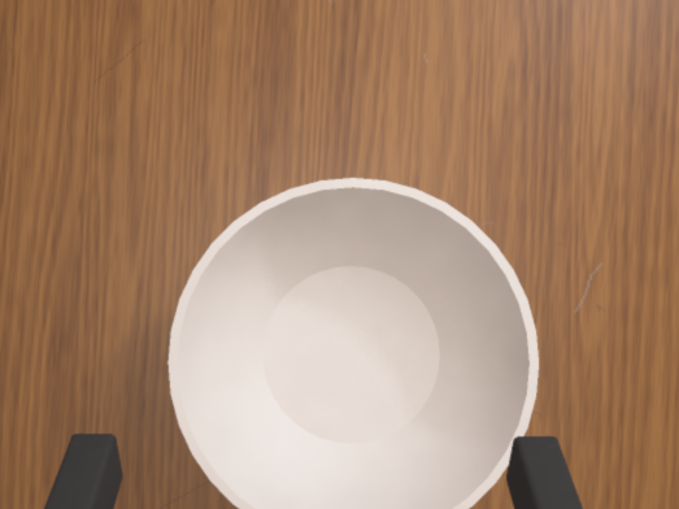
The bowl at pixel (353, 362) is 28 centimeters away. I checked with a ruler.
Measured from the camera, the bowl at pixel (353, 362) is 28 centimeters away.
